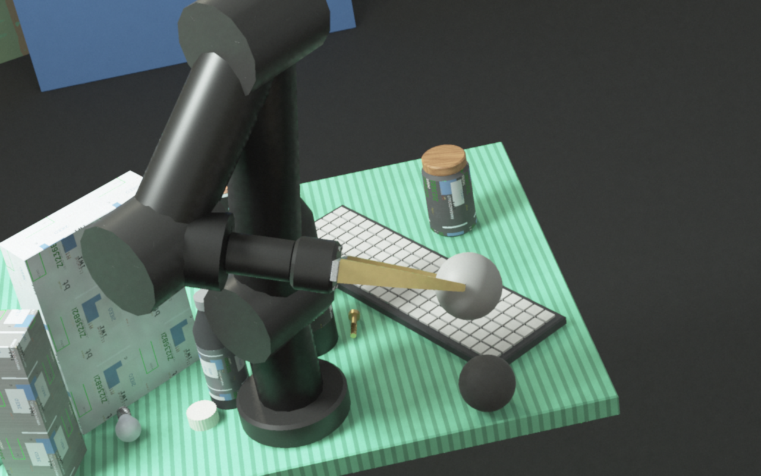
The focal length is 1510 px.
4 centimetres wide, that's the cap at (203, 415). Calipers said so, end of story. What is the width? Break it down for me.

Real span = 4.0 cm (your figure)
Answer: 4.0 cm
